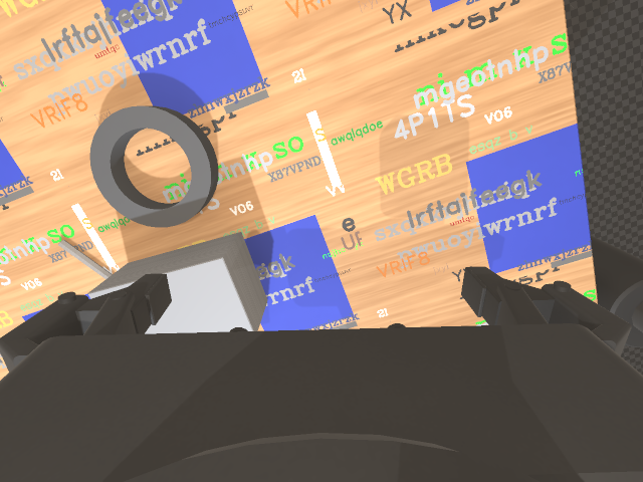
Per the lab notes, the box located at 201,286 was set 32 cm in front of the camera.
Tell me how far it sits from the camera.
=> 32 cm.
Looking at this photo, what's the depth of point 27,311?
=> The depth is 41.6 cm.
